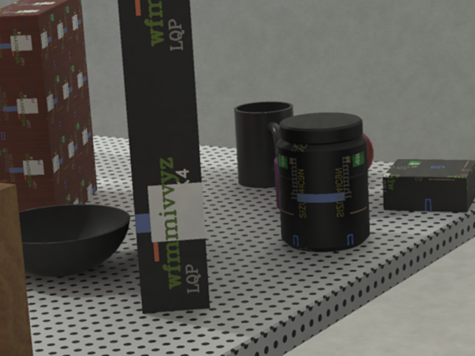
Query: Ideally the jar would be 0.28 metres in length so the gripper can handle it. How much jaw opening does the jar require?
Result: About 0.08 metres.
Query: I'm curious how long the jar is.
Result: close to 0.13 metres
